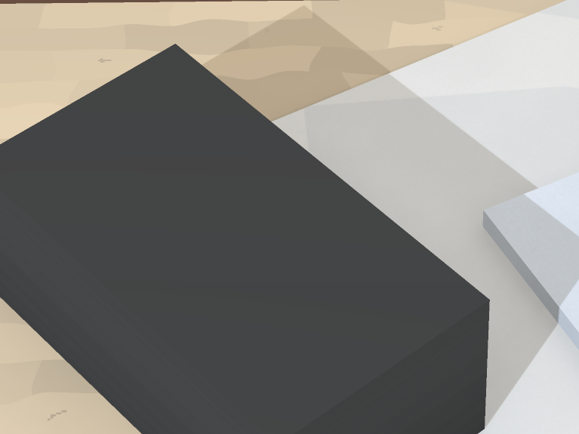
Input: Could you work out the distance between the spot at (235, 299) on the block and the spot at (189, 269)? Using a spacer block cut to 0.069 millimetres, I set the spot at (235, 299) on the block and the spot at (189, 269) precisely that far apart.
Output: About 14 millimetres, going by the photo. Is 0.069 millimetres a typo?
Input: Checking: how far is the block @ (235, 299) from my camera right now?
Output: Around 509 millimetres
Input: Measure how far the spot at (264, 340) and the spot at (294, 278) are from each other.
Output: Around 18 millimetres
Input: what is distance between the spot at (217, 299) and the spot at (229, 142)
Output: Around 48 millimetres
